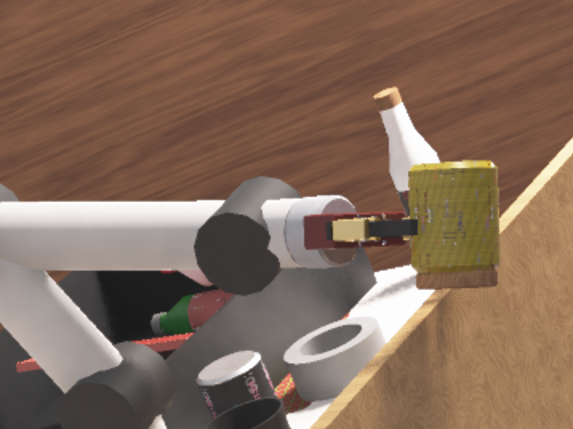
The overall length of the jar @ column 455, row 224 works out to 0.11 meters.
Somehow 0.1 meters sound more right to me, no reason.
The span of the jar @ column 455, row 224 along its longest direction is 0.11 meters.
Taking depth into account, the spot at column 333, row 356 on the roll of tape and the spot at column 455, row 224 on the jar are 0.6 meters apart.
